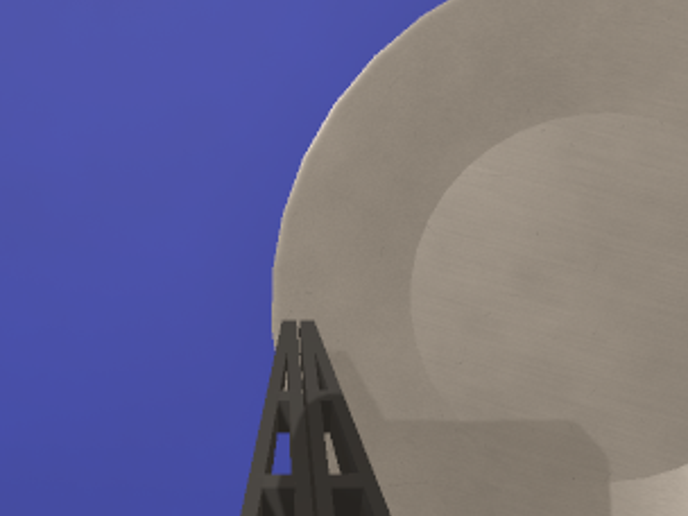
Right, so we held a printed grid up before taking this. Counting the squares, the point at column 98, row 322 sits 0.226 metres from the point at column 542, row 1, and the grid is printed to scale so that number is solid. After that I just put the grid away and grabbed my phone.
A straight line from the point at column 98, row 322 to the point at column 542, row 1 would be 0.226 metres long.
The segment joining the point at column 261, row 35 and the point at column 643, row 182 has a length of 0.17 metres.
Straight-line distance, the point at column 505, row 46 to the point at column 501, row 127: 0.032 metres.
